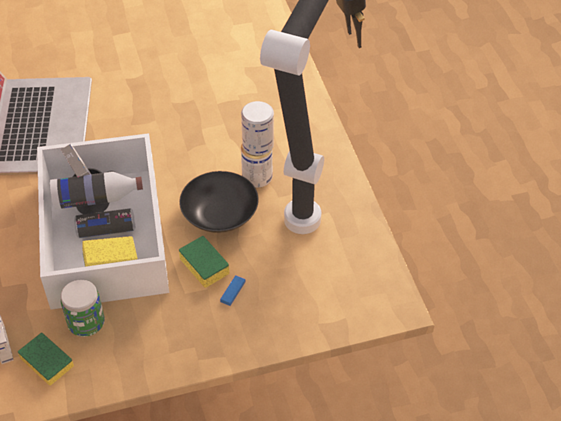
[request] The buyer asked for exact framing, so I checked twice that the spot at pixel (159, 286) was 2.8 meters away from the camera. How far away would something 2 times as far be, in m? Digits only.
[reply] 5.6
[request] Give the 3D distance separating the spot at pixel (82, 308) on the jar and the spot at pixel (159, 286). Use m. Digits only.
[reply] 0.25
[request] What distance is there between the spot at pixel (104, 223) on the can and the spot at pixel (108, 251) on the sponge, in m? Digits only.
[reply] 0.15
